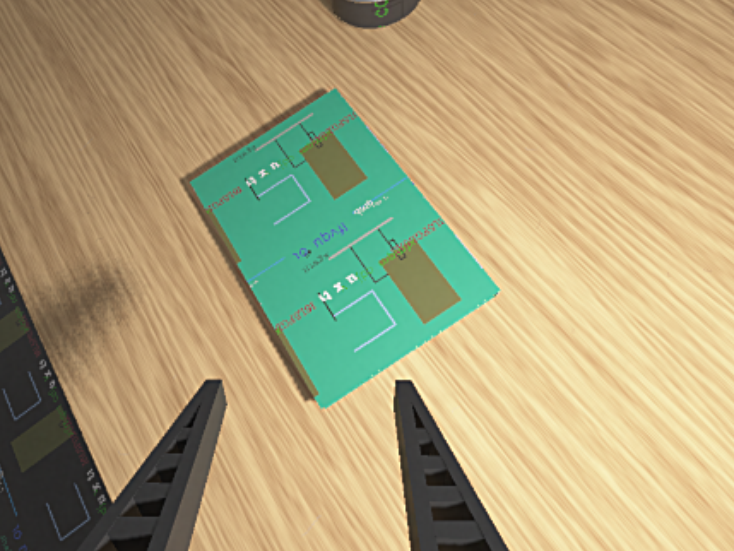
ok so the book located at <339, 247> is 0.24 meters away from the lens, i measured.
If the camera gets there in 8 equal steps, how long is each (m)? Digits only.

0.03

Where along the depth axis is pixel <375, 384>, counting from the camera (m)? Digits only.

0.231

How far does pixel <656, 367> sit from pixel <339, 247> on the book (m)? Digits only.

0.169

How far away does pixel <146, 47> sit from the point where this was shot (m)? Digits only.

0.314

